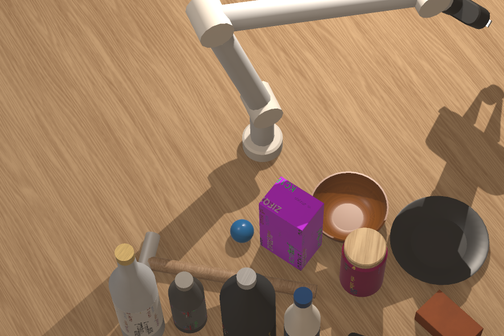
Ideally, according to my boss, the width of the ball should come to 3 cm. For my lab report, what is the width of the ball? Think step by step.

Depth ≈ 229.5 cm
Edges: (230, 231), (253, 231)
Size in pixels = 253 - 230 = 23 px
Focal length ≈ 1290 px
Real size = depth × size in pixels / focal length = 229.5 × 23 / 1290 = 4.1 cm
